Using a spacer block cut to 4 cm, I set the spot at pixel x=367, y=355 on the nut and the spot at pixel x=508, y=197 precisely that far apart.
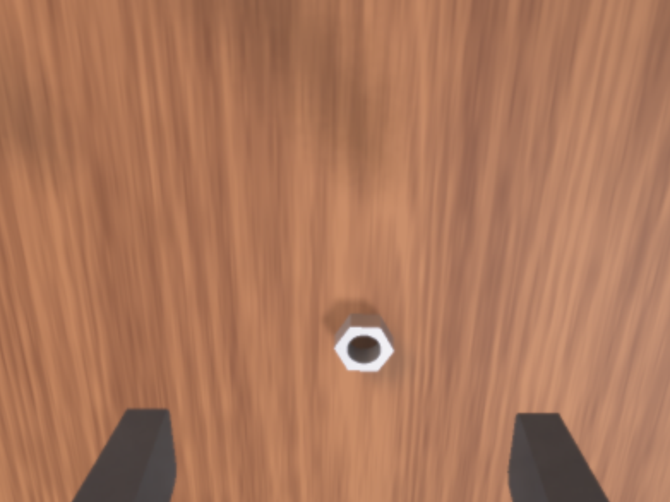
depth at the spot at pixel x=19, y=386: 16 cm.
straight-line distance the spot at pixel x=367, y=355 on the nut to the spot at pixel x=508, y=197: 4 cm.
